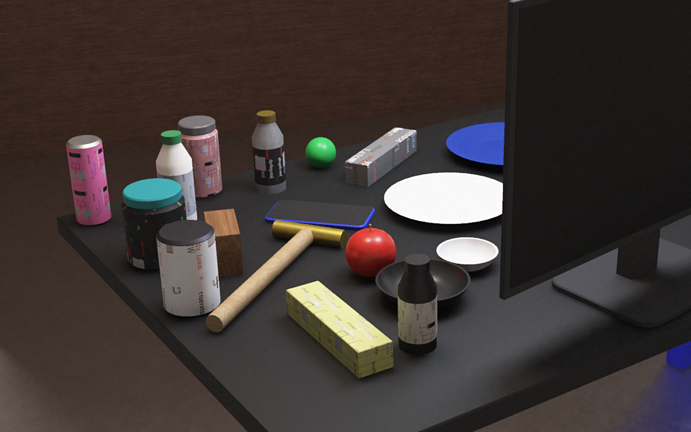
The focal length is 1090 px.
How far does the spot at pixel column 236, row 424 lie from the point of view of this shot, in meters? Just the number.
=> 2.8
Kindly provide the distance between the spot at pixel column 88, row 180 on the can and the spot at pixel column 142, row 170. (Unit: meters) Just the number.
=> 2.84
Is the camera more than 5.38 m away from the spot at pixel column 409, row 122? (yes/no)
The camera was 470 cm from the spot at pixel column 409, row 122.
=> No
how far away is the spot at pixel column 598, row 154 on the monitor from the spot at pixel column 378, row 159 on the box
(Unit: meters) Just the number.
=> 0.54
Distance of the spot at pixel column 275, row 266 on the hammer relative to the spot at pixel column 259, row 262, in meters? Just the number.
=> 0.07
